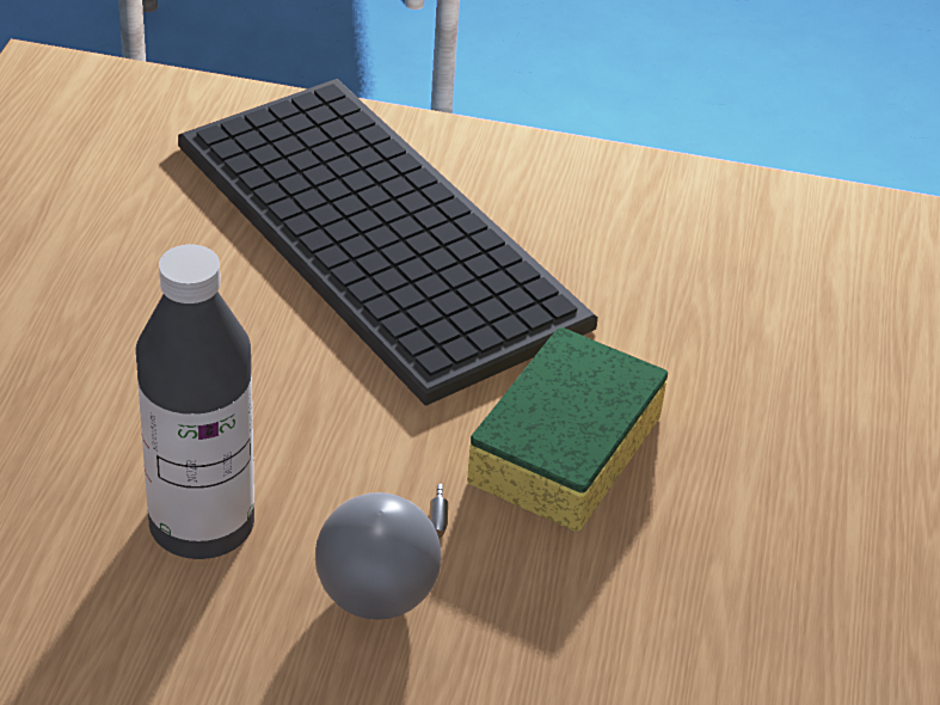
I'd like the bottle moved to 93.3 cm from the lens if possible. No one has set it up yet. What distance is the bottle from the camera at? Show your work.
Real size ≈ 5.7 cm
Edges: (140, 404), (251, 399)
Size in the image = √((251 − 140)² + (404 − 399)²) = 111 px
Focal length ≈ 1930 px
Depth = focal length × real size / size in the image = 1930 × 5.7 / 111 = 99.1 cm
